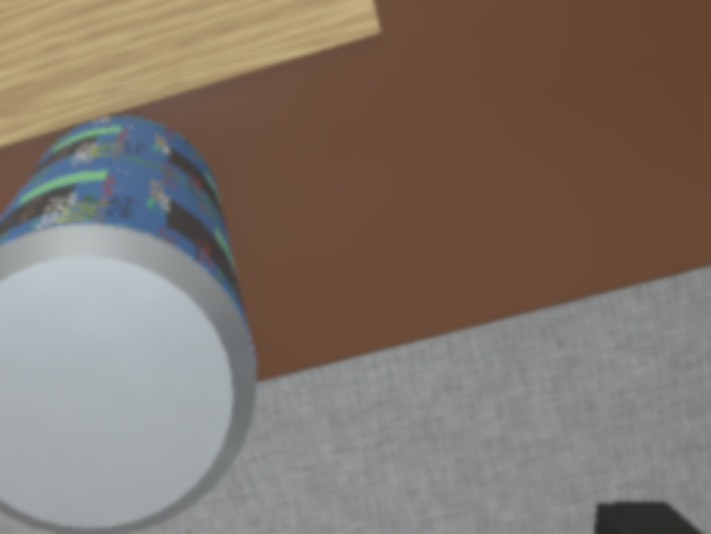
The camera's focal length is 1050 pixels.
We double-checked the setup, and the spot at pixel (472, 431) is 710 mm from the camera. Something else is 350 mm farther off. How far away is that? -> 1060 mm
